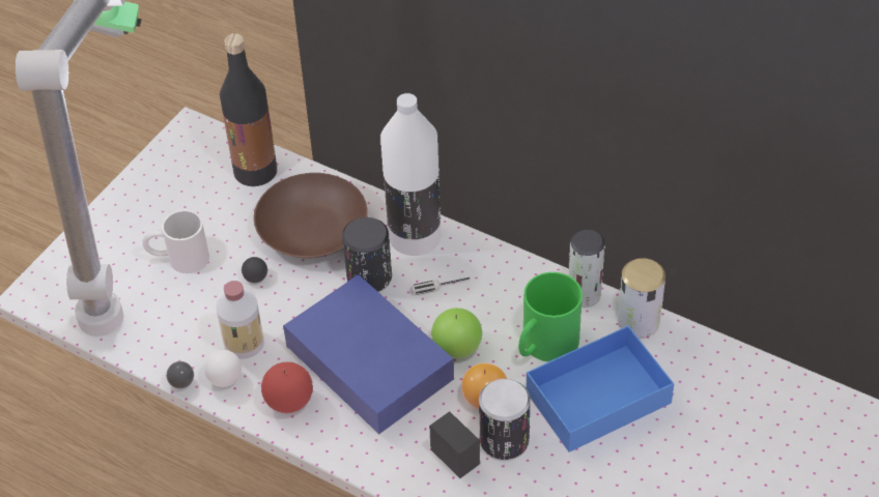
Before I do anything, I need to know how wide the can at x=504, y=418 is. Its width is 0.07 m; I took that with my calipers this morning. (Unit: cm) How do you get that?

True size = 7.0 cm (as stated)
Answer: 7.0 cm
